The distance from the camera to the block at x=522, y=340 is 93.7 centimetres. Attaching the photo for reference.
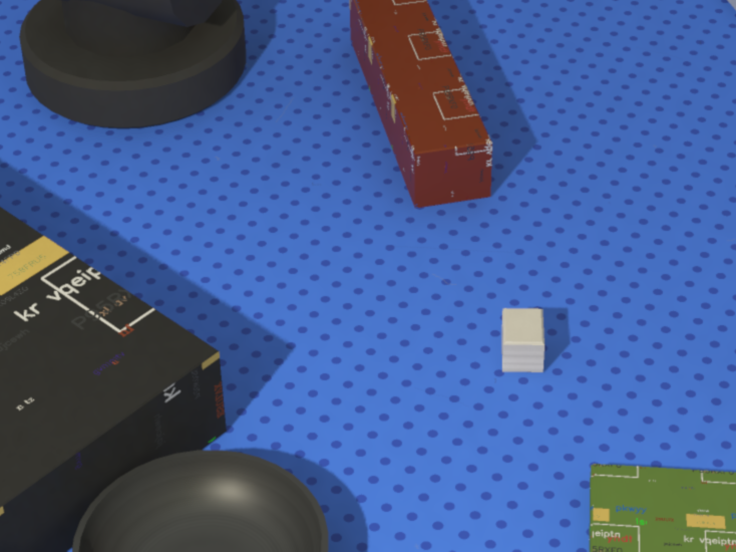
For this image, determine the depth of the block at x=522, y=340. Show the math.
Distance from the camera ≈ 93.7 cm, as given
There's nothing to calculate: the depth is 93.7 cm.
